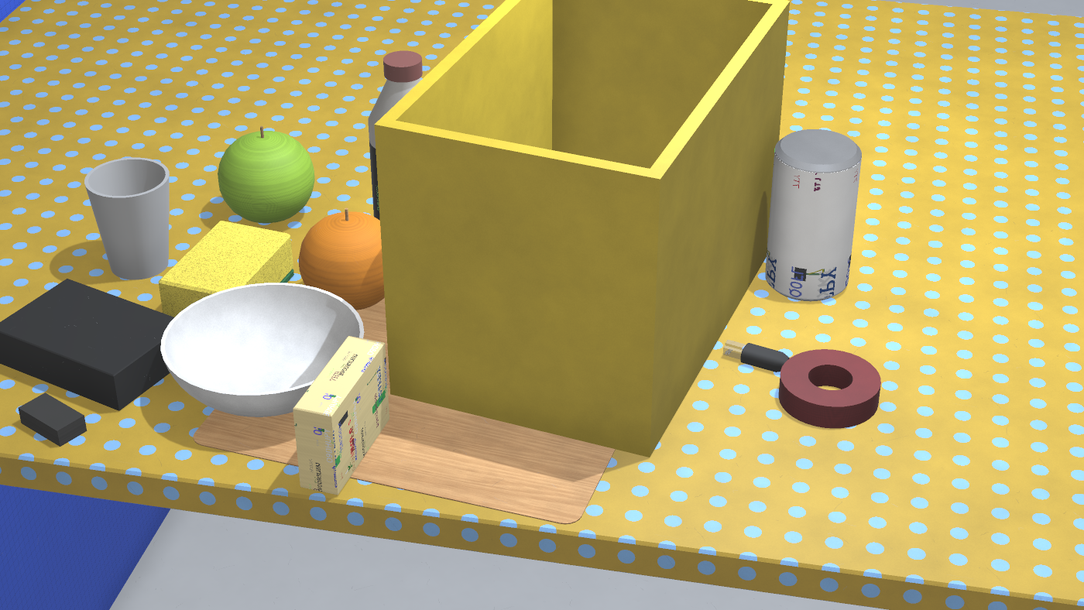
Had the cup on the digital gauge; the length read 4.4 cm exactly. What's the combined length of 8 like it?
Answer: That would be 35.2 cm.
